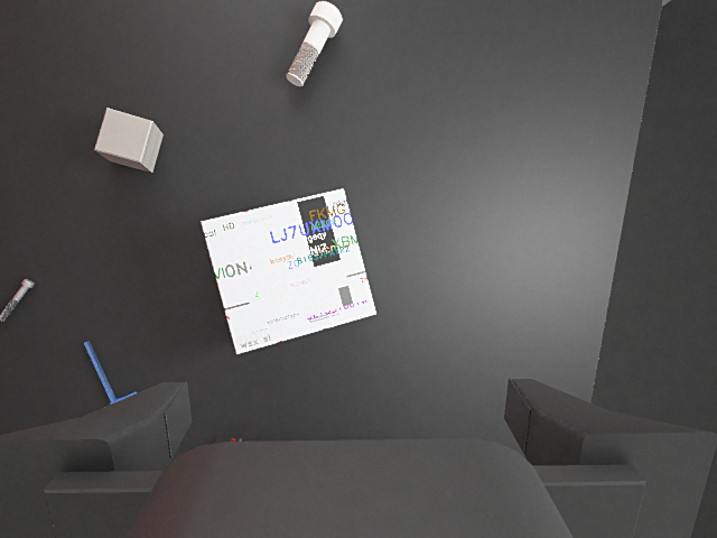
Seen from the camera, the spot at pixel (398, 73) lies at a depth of 0.492 m.
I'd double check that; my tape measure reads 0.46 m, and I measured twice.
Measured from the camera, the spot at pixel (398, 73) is 0.46 m away.
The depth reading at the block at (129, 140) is 0.376 m.
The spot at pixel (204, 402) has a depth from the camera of 0.417 m.
